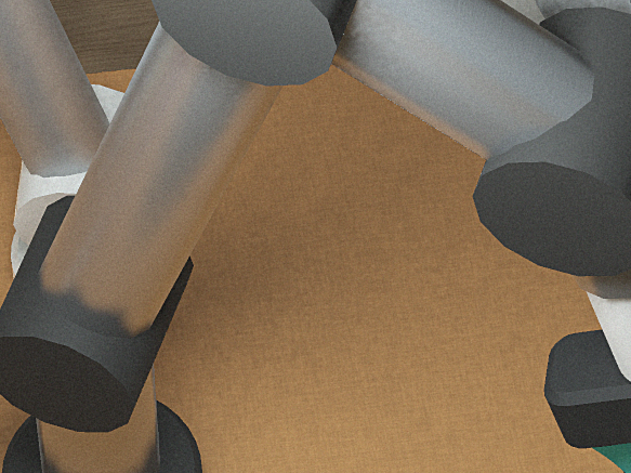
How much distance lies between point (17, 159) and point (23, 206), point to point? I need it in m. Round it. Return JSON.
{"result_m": 0.2}

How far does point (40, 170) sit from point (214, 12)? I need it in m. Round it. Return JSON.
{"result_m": 0.5}

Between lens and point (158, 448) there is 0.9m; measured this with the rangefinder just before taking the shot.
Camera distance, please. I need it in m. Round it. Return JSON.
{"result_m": 0.9}

